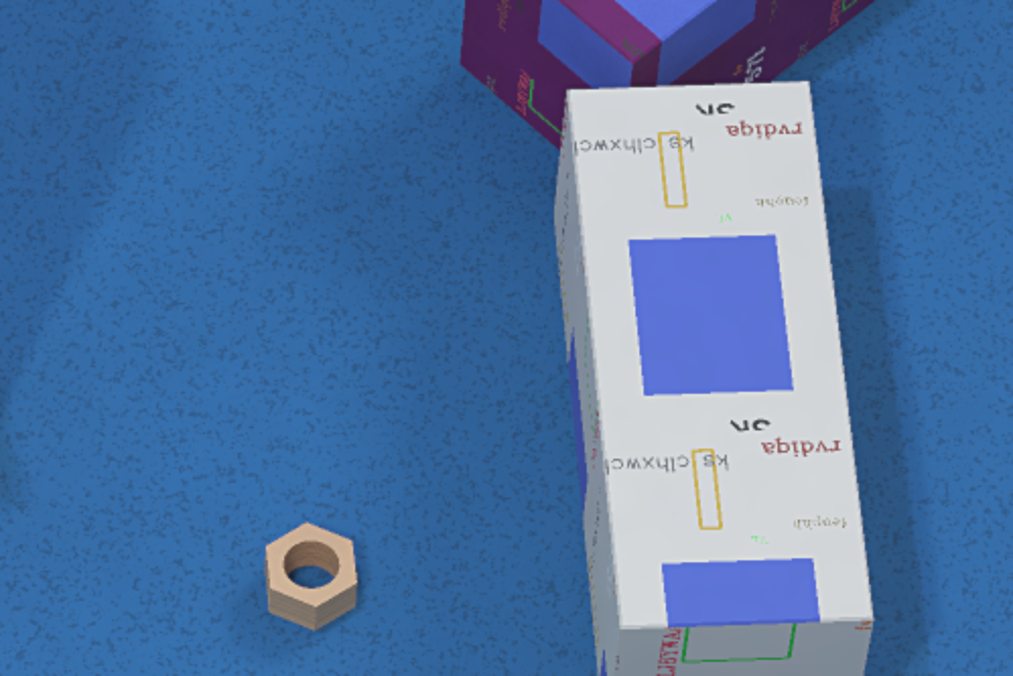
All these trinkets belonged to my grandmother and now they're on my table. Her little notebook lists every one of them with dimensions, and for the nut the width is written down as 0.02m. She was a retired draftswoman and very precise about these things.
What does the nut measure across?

0.02m.

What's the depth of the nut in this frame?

1.62m.

